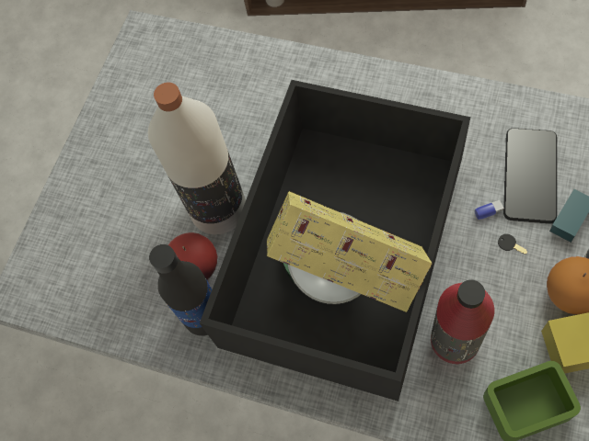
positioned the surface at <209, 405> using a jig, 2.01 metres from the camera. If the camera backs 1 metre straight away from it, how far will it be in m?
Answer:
Going by the figure you gave, it's 3.01 metres.
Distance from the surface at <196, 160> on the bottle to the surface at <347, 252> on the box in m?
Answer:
Straight line: 0.251 metres.
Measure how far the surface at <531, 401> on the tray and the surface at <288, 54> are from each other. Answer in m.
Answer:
Straight line: 0.765 metres.
